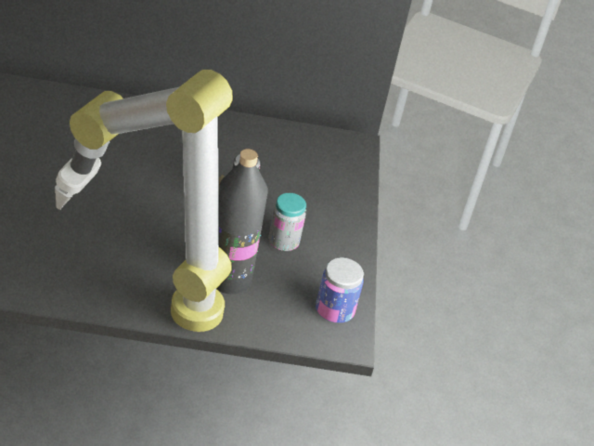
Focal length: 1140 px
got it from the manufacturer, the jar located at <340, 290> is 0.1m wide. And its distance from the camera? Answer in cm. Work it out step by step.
Actual size ~ 10.0 cm, as given
Edges: (320, 285), (359, 294)
Size in pixels = sqrt((359 - 320)**2 + (294 - 285)**2) = 40 px
Distance from the camera = focal length * actual size / size in pixels = 1140 * 10.0 / 40 = 285.0 cm
